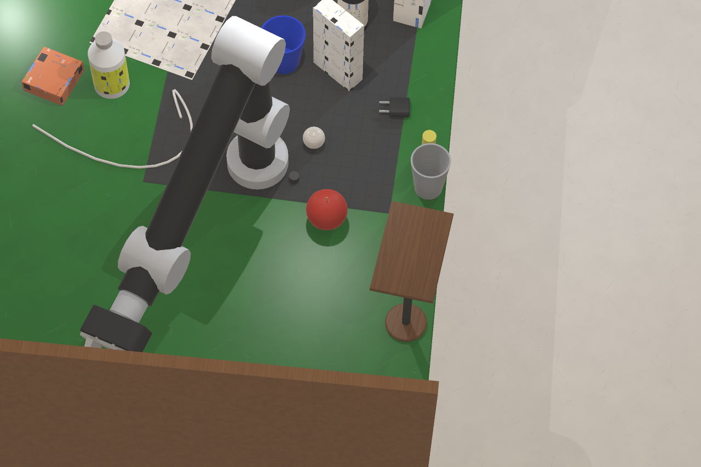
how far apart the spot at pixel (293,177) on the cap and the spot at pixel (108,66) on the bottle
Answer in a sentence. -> A string stretched from the spot at pixel (293,177) on the cap to the spot at pixel (108,66) on the bottle would measure 0.38 m.
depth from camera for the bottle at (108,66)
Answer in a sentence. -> The range from the camera to the bottle at (108,66) is 3.35 m.
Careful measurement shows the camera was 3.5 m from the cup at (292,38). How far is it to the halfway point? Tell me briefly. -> That would be 1.75 m.
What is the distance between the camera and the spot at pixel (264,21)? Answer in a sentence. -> The distance from the camera to the spot at pixel (264,21) is 3.56 m.
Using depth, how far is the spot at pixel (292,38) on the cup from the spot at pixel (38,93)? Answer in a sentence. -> Between the spot at pixel (292,38) on the cup and the spot at pixel (38,93), the distance is 0.48 m.
